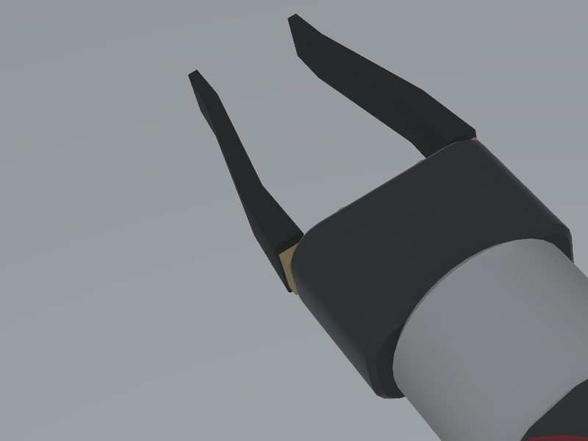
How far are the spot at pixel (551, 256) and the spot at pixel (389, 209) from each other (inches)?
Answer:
2.4 inches
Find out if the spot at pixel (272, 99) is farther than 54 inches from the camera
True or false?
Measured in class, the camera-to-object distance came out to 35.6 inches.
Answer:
false
